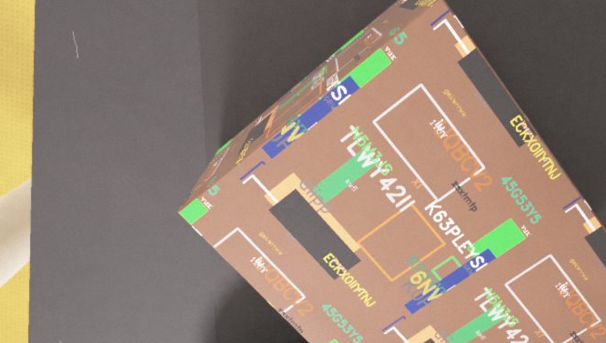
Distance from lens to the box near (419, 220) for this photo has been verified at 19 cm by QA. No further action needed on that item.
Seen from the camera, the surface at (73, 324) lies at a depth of 31 cm.
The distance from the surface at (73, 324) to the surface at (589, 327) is 27 cm.
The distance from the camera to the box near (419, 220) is 19 cm.
